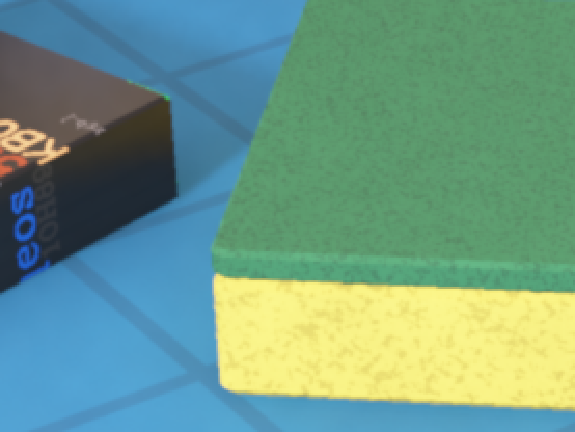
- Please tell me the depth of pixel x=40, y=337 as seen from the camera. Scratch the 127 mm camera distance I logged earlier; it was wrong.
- 554 mm
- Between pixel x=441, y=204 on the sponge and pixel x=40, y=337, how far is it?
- 83 mm
